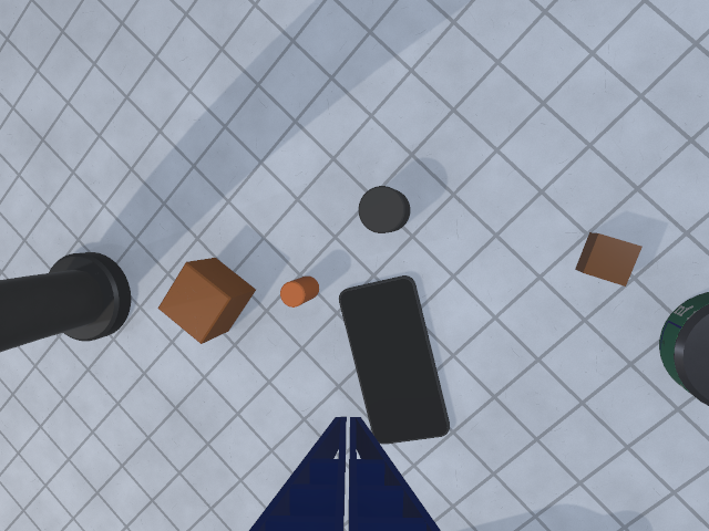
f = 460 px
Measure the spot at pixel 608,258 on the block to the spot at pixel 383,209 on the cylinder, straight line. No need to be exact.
about 17 centimetres
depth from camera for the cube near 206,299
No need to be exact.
about 39 centimetres
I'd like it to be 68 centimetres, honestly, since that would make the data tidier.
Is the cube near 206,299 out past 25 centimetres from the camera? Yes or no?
yes
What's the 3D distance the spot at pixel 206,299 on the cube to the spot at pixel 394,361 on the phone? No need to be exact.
about 17 centimetres
